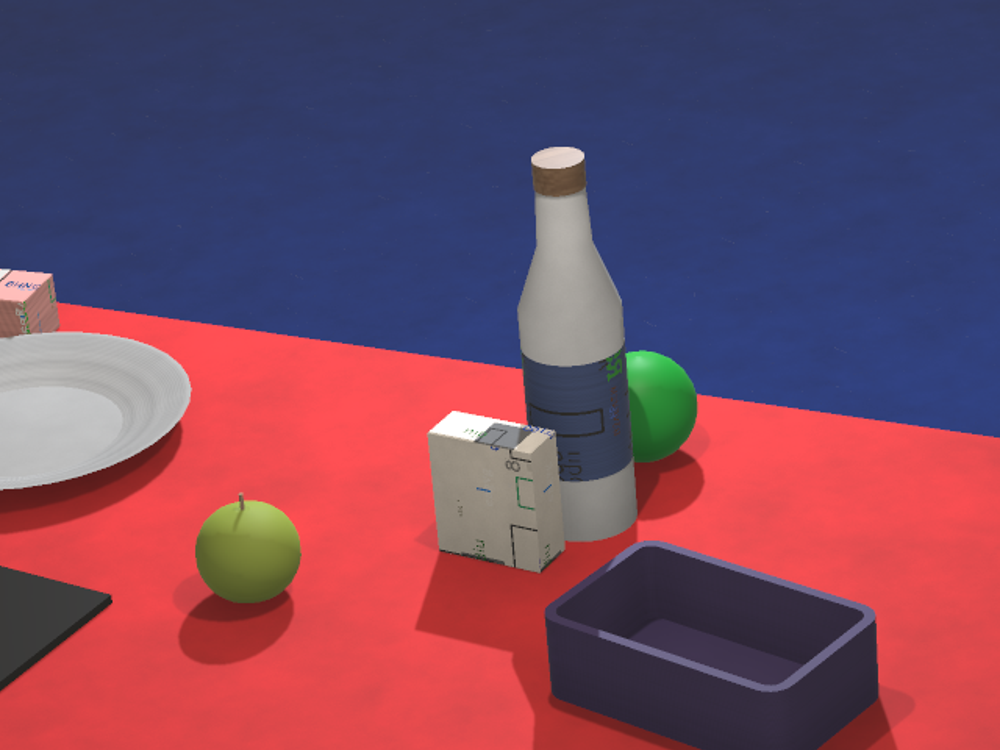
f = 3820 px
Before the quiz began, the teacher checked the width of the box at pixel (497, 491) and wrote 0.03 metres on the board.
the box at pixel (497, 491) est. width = 0.03 metres.
